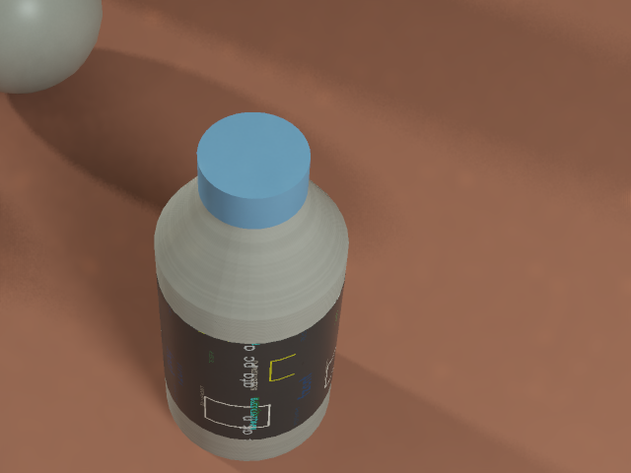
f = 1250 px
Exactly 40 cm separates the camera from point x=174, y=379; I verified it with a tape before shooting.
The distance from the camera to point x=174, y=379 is 40 cm.
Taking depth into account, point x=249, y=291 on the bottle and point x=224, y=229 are 1.9 cm apart.
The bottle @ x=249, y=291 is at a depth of 34.5 cm.
